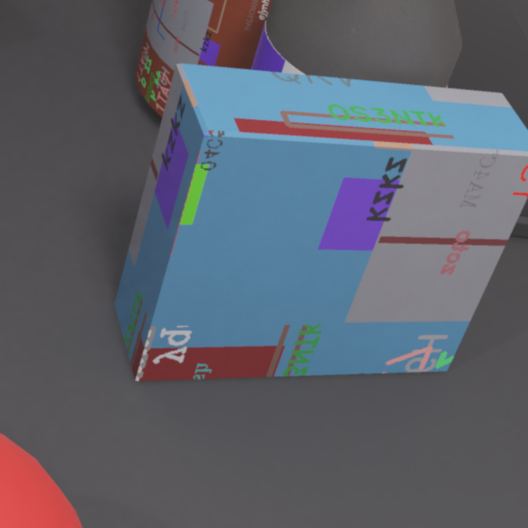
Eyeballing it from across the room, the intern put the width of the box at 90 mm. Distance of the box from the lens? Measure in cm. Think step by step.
Actual span ≈ 8.8 cm
Edges: (136, 220), (500, 253)
Span in pixels = sqrt((500 - 136)^2 + (253 - 220)^2) = 365 px
Focal length ≈ 1270 px
Depth = focal length * actual span / span in pixels = 1270 * 8.8 / 365 = 30.6 cm
